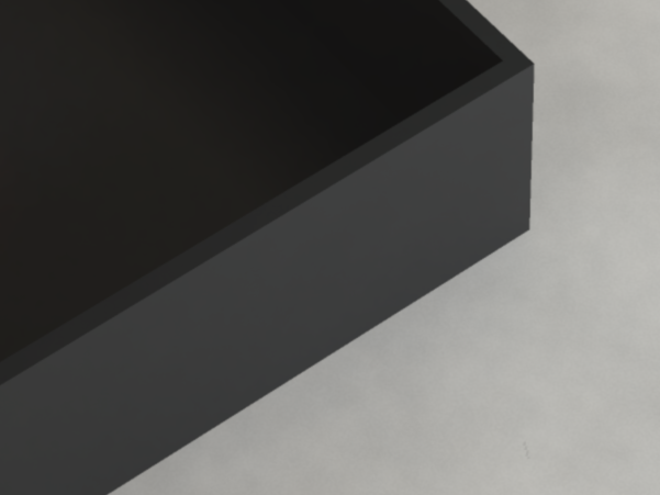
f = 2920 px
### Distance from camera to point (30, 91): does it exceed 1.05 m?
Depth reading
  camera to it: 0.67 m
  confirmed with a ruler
No.

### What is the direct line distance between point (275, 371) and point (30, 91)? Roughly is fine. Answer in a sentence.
A straight line from point (275, 371) to point (30, 91) would be 0.1 m long.

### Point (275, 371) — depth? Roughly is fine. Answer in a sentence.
Seen from the camera, point (275, 371) lies at a depth of 0.61 m.

